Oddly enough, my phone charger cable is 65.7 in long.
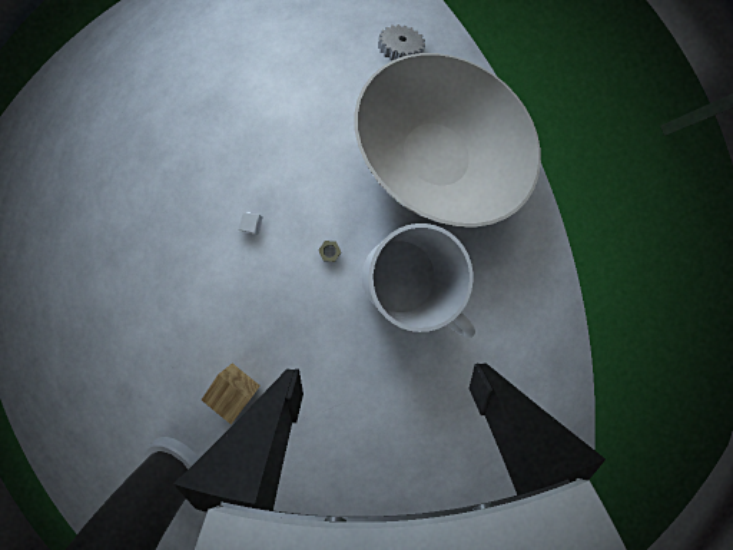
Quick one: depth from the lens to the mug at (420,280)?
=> Measured from the camera, the mug at (420,280) is 11.4 in away.
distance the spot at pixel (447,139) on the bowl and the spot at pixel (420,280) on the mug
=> Going straight from the spot at pixel (447,139) on the bowl to the spot at pixel (420,280) on the mug covers 6.3 in.
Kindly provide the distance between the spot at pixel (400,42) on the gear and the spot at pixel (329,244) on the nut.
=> The straight-line distance between the spot at pixel (400,42) on the gear and the spot at pixel (329,244) on the nut is 10.4 in.
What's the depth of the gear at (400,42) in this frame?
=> Along the camera's viewing axis, the gear at (400,42) is 10.8 in out.
